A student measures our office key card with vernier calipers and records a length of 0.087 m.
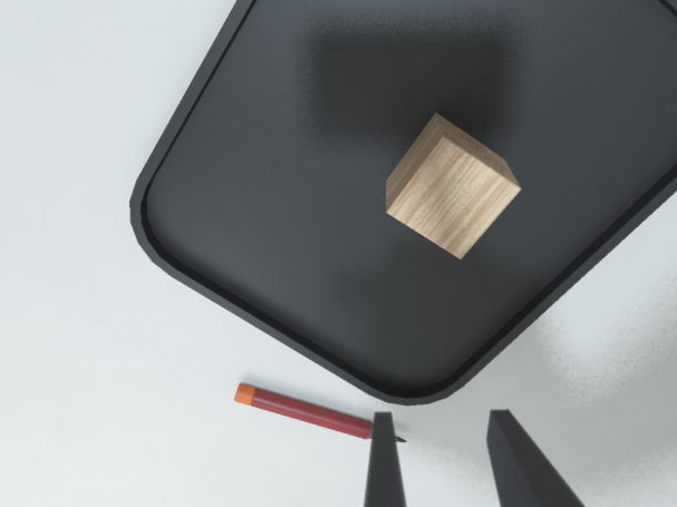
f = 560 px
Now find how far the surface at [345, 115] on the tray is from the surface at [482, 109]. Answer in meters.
My estimate is 0.076 m.
